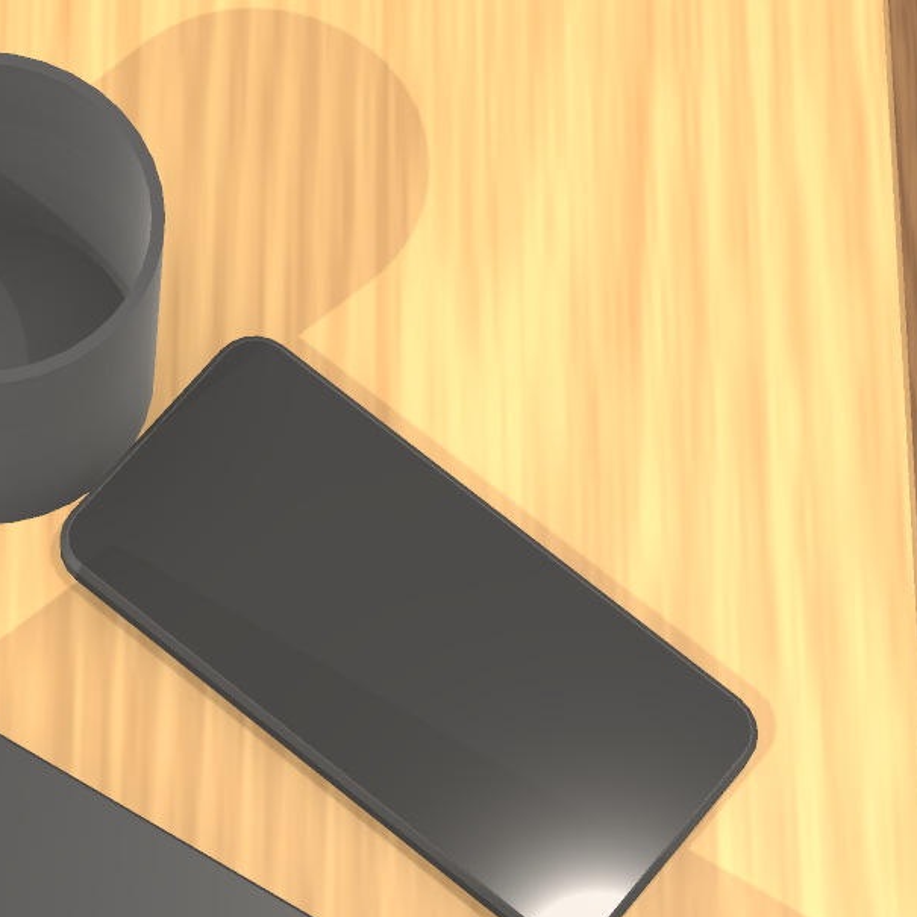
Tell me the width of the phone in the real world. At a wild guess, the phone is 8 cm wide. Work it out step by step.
Depth ~ 80.1 cm
Endpoints: (308, 763), (505, 517)
Apparent size = sqrt((505 - 308)**2 + (763 - 517)**2) = 315 px
Focal length ~ 3450 px
True size = depth * apparent size / focal length = 80.1 * 315 / 3450 = 7.3 cm
